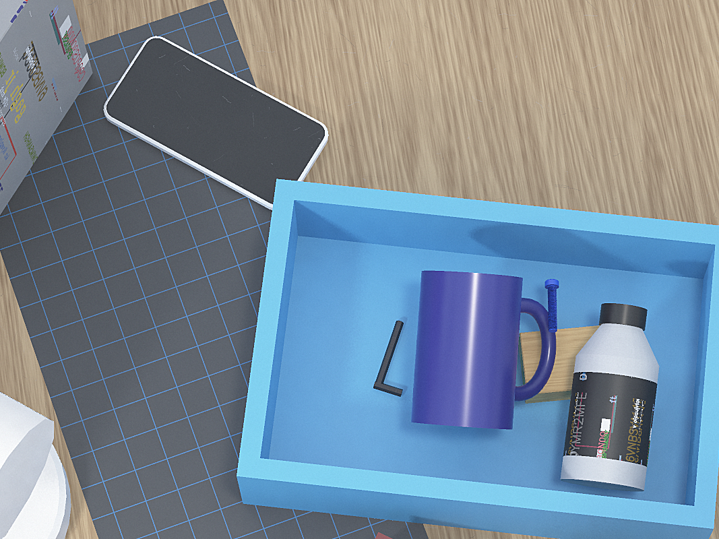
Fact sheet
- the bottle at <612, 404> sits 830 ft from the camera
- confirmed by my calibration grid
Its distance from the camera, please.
That 830 ft doesn't fit this picture. I'd estimate 5.7 ft.
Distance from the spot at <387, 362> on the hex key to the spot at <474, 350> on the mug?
Looks like 0.4 ft.
